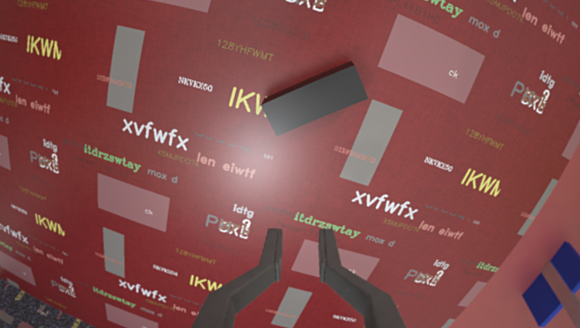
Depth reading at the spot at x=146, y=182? 43.9 centimetres
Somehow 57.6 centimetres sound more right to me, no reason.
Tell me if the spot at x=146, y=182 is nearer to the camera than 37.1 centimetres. no
